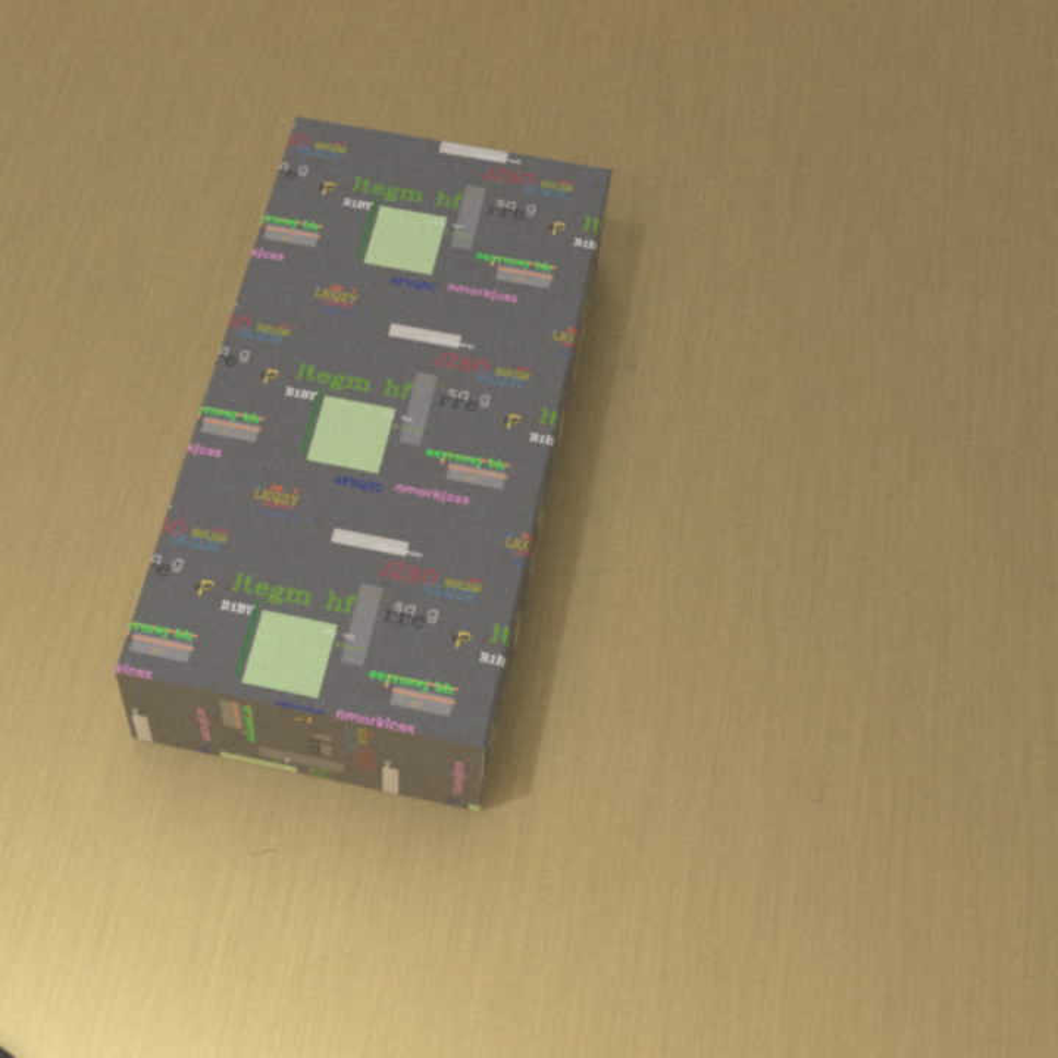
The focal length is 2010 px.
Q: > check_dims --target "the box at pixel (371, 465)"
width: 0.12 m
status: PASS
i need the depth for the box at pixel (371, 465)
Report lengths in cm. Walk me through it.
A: True span = 12.0 cm (given)
Edges: (199, 416), (548, 492)
Apparent span = sqrt((548 - 199)^2 + (492 - 416)^2) = 357 px
Distance from the camera = focal length * true span / apparent span = 2010 * 12.0 / 357 = 67.6 cm
